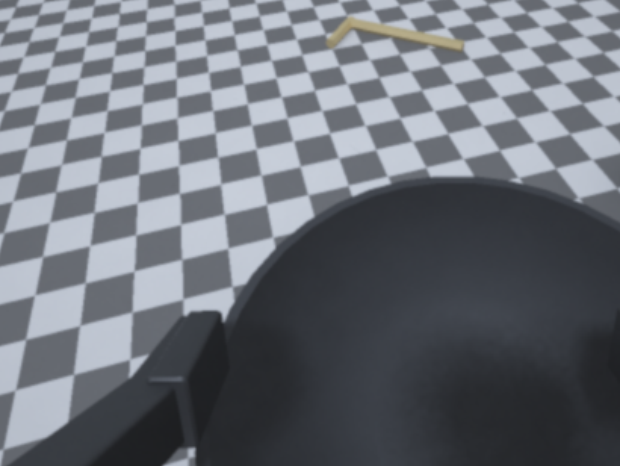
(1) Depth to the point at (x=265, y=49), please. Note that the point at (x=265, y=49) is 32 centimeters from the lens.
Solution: 32 centimeters
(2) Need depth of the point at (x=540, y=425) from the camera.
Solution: around 15.5 centimeters
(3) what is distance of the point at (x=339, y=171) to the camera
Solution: around 24.2 centimeters
